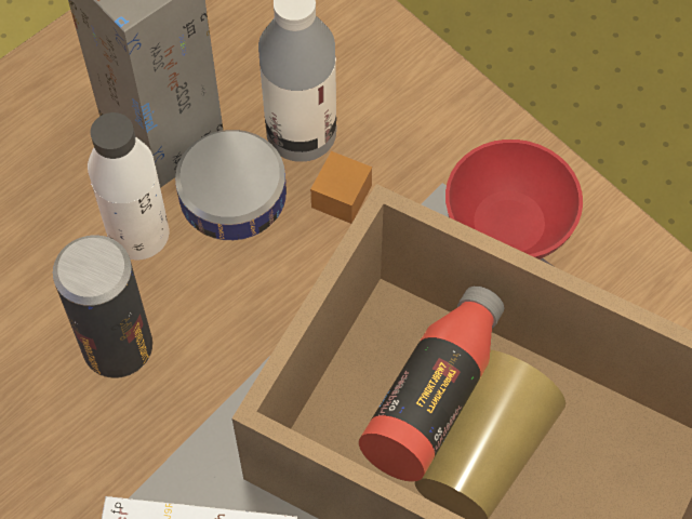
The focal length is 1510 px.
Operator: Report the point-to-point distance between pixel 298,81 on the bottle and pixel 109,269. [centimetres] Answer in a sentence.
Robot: From pixel 298,81 on the bottle to pixel 109,269 it is 20.8 cm.
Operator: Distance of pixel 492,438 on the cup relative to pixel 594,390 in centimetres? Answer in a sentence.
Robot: The vector from pixel 492,438 on the cup to pixel 594,390 has a length of 12.8 cm.
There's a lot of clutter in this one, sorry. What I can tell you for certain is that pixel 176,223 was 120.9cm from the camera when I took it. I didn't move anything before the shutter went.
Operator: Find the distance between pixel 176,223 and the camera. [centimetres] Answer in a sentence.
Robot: Relative to the camera, pixel 176,223 sits at a depth of 120.9 cm.
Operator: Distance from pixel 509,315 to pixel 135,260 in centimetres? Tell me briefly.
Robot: The straight-line distance between pixel 135,260 and pixel 509,315 is 30 cm.
